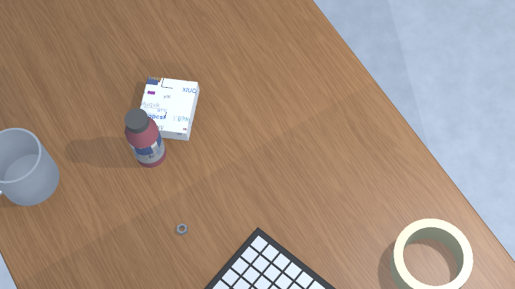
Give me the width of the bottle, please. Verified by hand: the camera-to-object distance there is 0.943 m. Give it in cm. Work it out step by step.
Depth = 94.3 cm (as stated)
Opposite edges: (129, 143), (159, 131)
Apparent span = sqrt((159 - 129)^2 + (143 - 131)^2) = 32 px
Focal length: about 780 px
Real span = depth * apparent span / focal length = 94.3 * 32 / 780 = 3.9 cm
